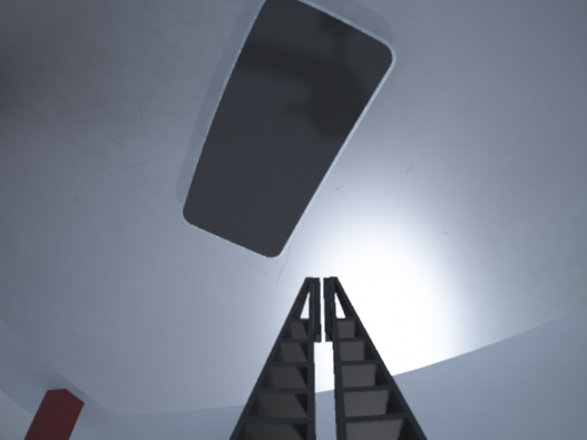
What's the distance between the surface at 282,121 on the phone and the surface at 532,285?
Approximately 23.4 centimeters.
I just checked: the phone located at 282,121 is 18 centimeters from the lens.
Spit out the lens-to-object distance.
Depth: 18 centimeters.
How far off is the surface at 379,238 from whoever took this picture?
Depth: 22.3 centimeters.
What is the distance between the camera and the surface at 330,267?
24.1 centimeters.
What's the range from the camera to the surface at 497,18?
It's 13.9 centimeters away.
